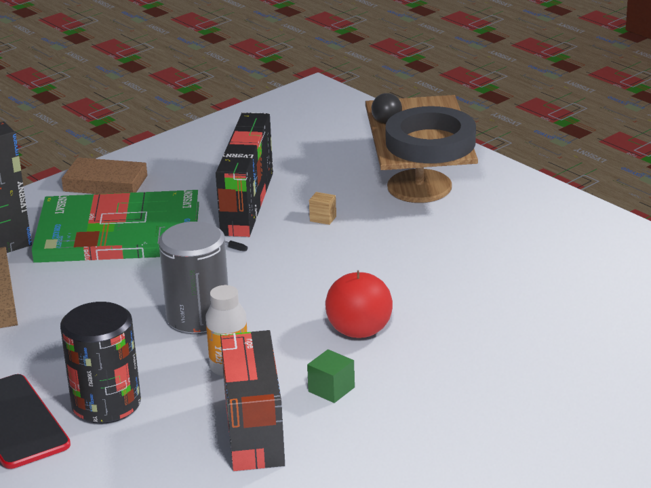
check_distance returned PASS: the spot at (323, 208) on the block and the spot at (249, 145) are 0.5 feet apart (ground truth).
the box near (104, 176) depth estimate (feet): 8.6
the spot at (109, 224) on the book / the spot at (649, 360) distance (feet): 2.8
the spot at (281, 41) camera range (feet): 20
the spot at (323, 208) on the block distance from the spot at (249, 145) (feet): 0.5
